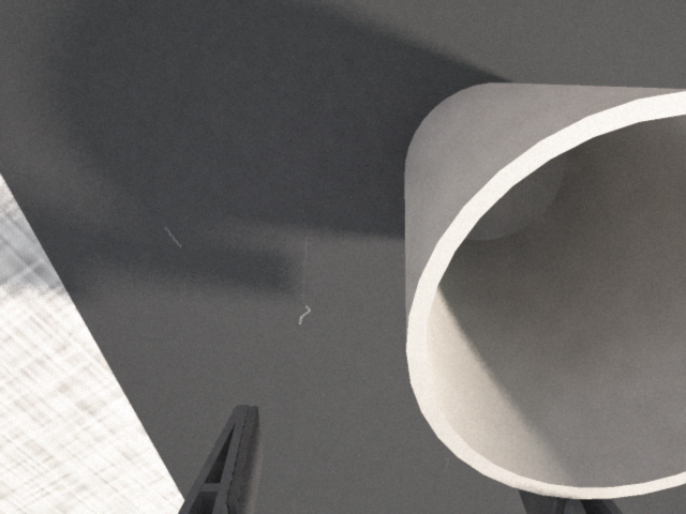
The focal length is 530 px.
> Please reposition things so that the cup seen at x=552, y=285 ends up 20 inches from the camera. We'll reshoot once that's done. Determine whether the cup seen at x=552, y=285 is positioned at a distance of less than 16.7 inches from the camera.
Yes
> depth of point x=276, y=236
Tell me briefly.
That's 7 inches.
